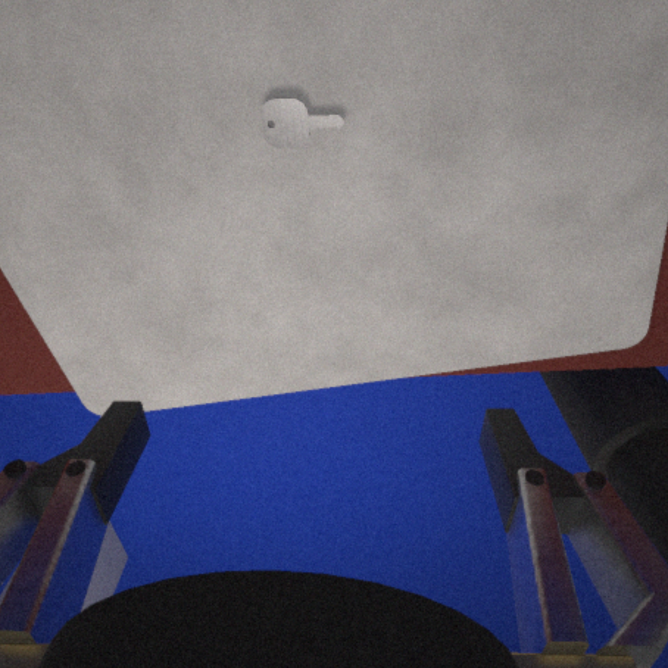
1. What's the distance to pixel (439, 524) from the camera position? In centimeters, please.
Somewhere near 148 cm.
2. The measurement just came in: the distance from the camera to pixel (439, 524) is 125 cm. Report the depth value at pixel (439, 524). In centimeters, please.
125 cm.
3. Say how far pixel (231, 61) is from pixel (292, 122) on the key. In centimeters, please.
Straight line: 4 cm.
